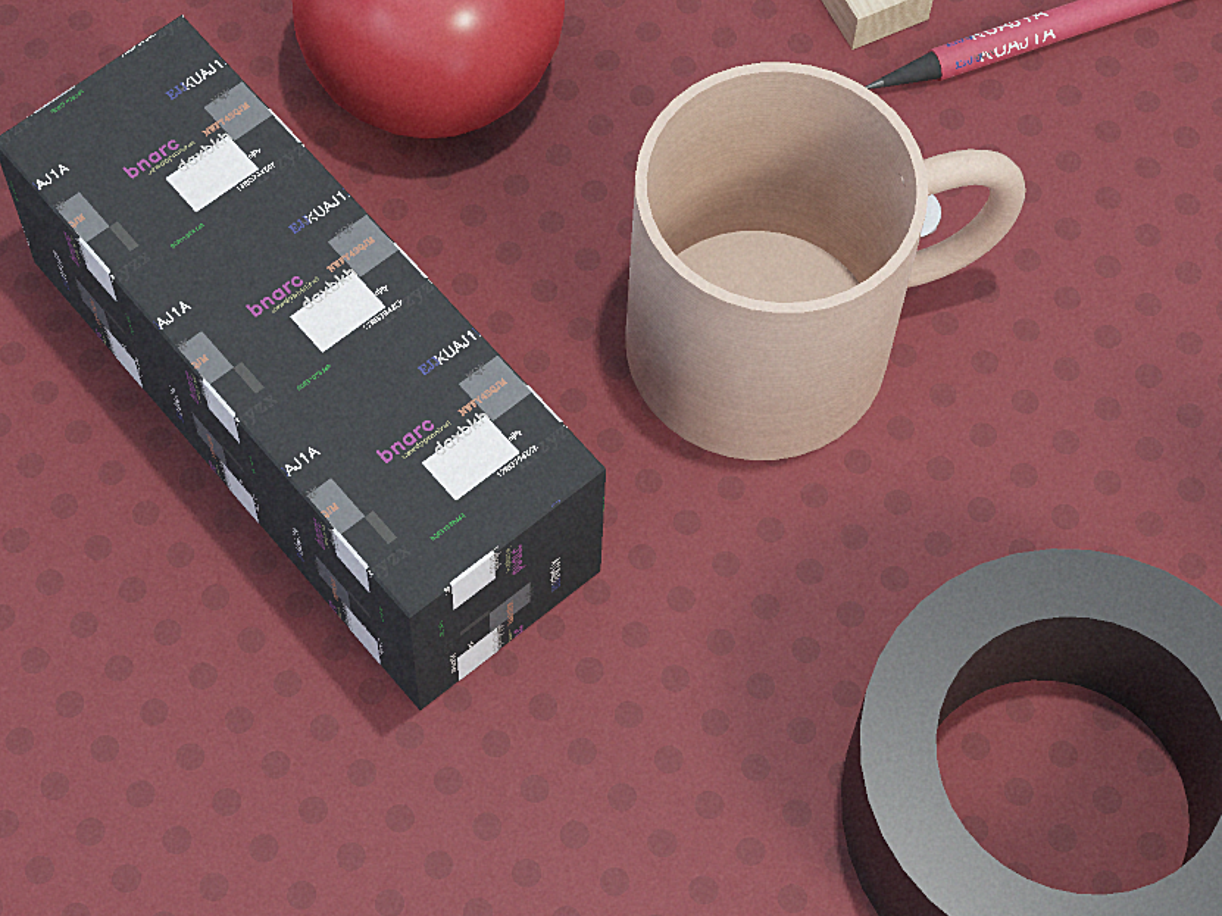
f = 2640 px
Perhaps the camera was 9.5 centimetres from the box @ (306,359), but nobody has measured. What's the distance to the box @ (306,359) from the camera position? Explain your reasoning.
Actual size: about 20.1 cm
Edge pixels: (78, 84), (537, 618)
Size in the image = sqrt((537 - 78)^2 + (618 - 84)^2) = 704 px
Depth = focal length * actual size / size in the image = 2640 * 20.1 / 704 = 75.4 cm
